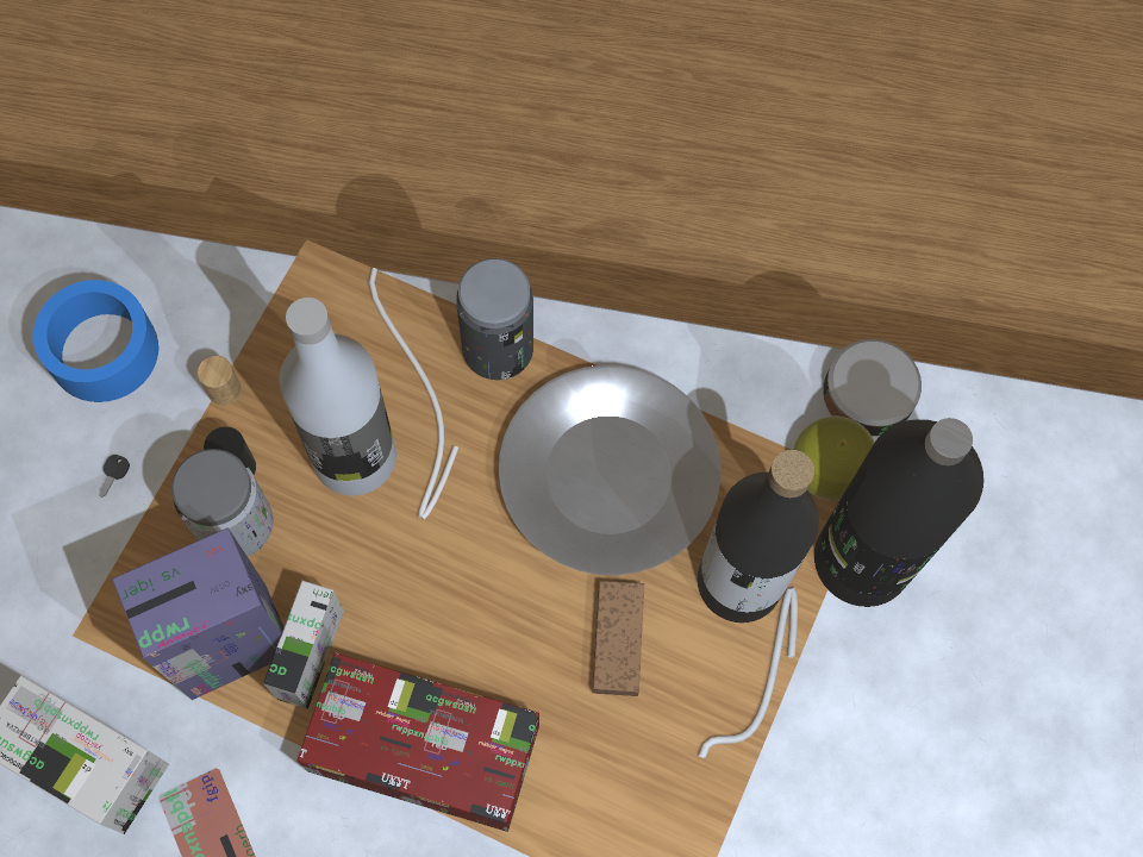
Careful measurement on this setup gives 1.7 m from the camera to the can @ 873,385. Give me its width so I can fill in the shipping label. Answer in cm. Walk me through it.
Depth = 170.0 cm, as given
Edge pixels: (831, 363), (915, 406)
Size in pixels = √((915 - 831)² + (406 - 363)²) = 94 px
Focal length ≈ 1530 px
Actual size = depth · size in pixels / focal length = 170.0 · 94 / 1530 = 10.4 cm
